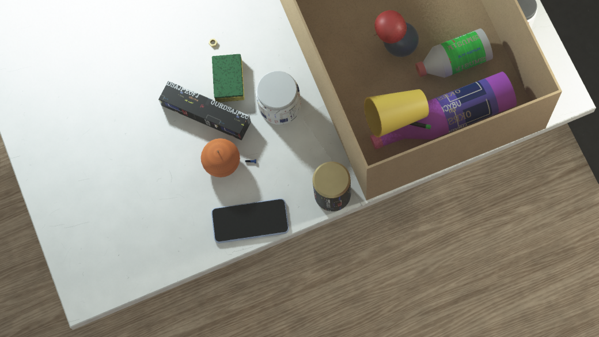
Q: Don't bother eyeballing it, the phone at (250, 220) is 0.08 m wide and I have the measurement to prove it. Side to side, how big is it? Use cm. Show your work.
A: Actual span = 8.0 cm (given)
No estimate is needed, so the answer is 8.0 cm.
